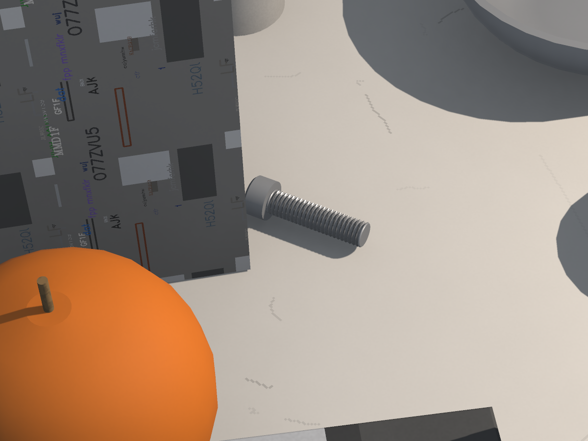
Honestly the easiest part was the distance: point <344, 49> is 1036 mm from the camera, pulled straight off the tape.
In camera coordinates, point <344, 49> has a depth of 1036 mm.
